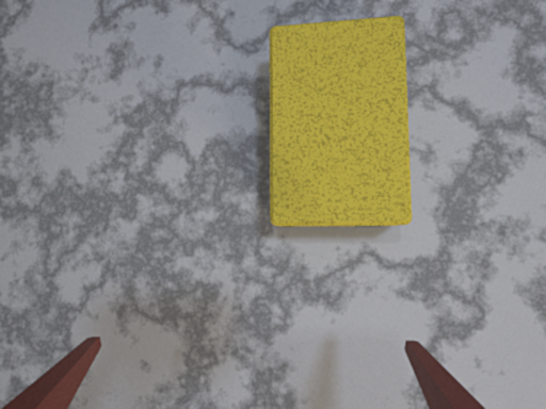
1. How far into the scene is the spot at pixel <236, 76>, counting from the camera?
0.216 m.
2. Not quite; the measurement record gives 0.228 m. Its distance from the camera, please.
0.228 m.
